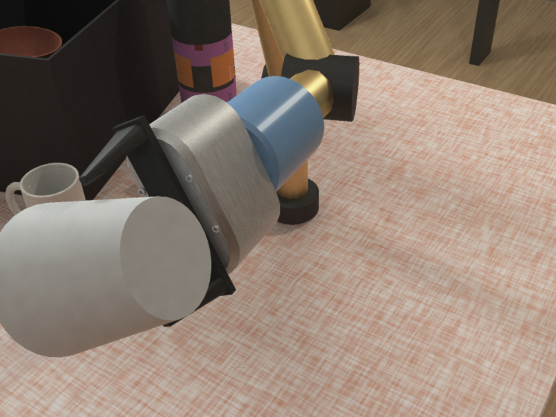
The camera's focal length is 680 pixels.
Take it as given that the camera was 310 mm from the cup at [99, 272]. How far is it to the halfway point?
That comes to 155 mm.

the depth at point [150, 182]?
The depth is 394 mm.

